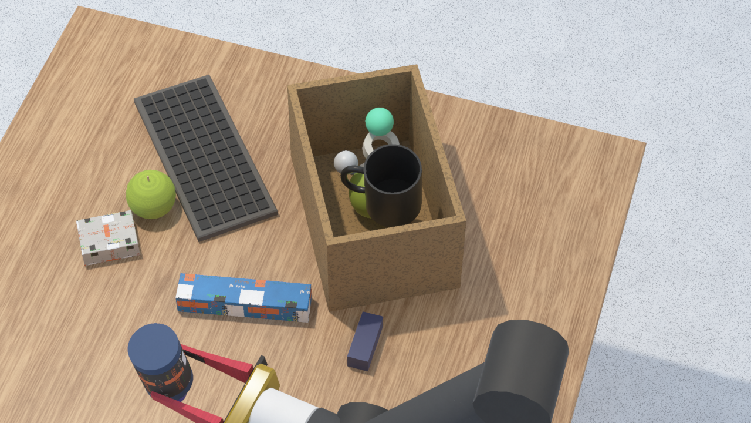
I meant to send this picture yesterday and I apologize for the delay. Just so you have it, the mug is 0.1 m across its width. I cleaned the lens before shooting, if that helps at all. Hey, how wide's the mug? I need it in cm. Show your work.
Actual span = 10.0 cm, as given
No estimate is needed, so the answer is 10.0 cm.
